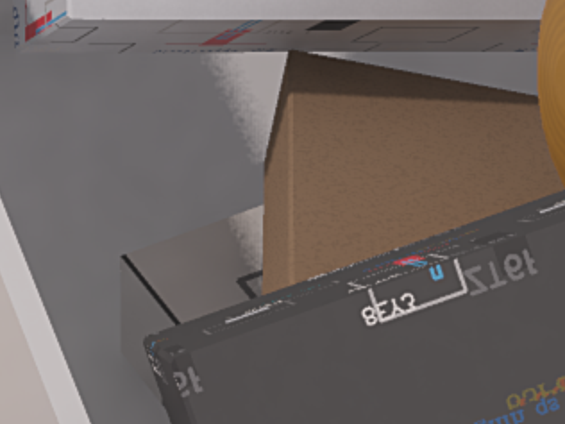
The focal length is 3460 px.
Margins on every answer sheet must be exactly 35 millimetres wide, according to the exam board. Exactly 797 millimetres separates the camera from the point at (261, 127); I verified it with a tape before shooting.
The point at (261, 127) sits 797 millimetres from the camera.
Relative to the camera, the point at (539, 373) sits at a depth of 531 millimetres.
